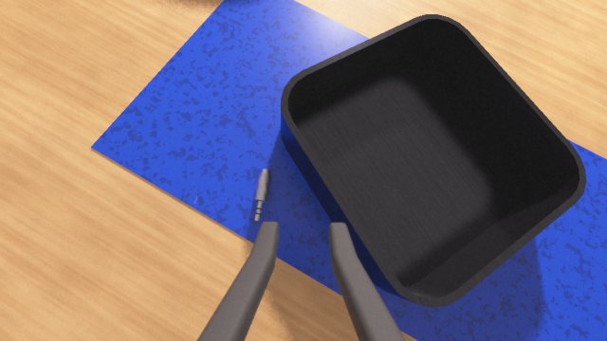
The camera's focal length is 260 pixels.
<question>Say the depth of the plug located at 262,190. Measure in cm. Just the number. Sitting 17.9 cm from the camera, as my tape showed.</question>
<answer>17.9</answer>
